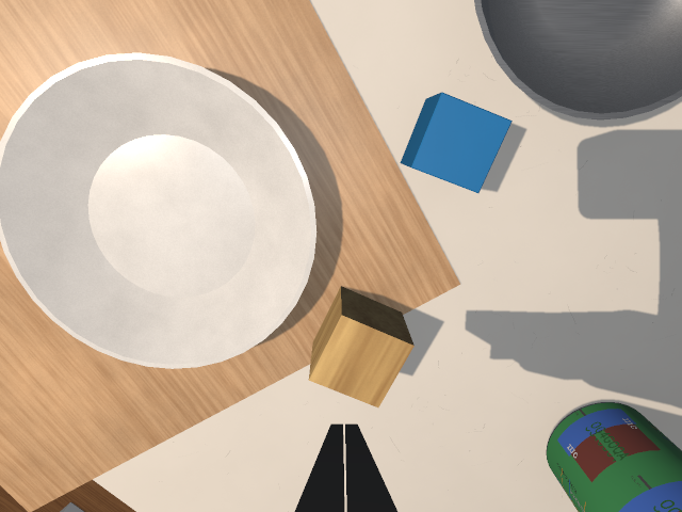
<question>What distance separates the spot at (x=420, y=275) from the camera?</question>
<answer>roughly 25.3 cm</answer>
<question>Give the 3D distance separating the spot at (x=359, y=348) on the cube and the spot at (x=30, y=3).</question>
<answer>roughly 24.9 cm</answer>
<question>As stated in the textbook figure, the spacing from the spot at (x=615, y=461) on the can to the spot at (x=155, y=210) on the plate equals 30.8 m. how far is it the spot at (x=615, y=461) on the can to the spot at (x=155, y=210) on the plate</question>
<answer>It looks closer to 30.8 cm, so I'd double-check that 30.8 m.</answer>
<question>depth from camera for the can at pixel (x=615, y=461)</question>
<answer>roughly 23.7 cm</answer>
